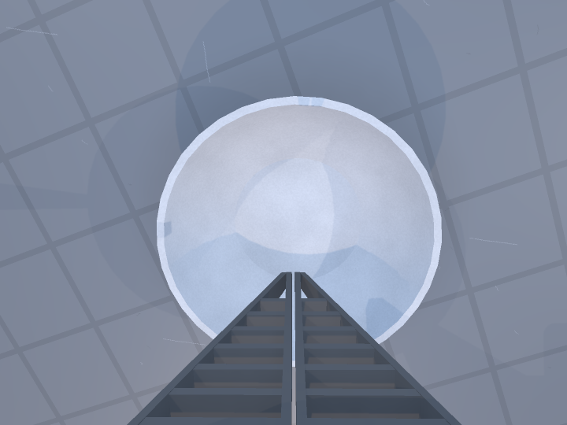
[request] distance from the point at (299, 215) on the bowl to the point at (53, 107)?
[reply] approximately 125 mm
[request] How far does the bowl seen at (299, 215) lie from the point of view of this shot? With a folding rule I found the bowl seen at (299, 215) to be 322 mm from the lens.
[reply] 322 mm
